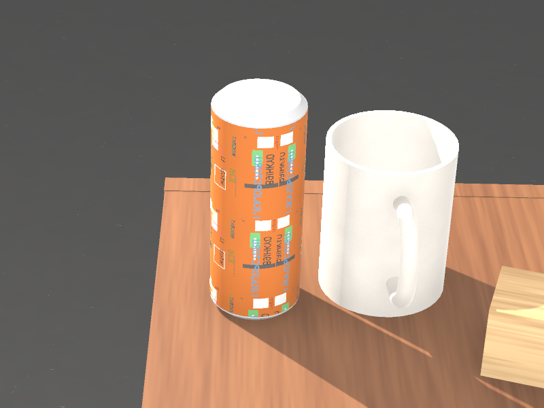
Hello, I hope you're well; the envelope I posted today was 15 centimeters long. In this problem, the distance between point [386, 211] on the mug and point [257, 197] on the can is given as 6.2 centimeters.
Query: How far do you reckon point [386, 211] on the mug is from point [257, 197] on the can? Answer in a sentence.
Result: No need to estimate: it's 6.2 centimeters.
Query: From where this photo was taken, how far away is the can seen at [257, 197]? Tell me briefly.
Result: 64.8 centimeters.
